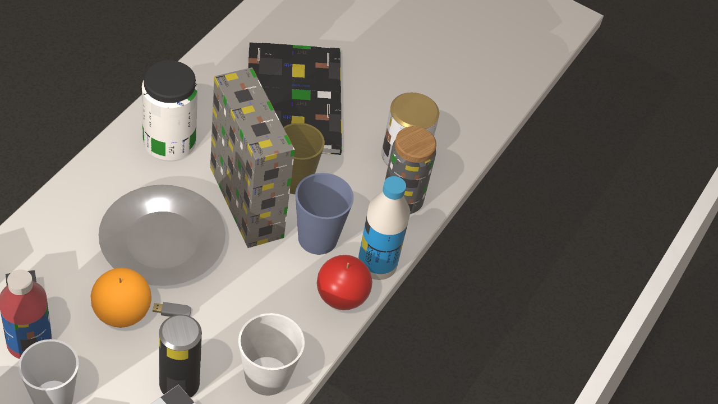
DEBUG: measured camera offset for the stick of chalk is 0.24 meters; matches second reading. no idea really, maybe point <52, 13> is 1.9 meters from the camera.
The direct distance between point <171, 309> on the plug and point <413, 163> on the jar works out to 0.4 meters.
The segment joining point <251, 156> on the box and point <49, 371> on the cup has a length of 0.4 meters.
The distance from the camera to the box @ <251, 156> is 1.7 meters.
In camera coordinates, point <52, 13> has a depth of 3 meters.
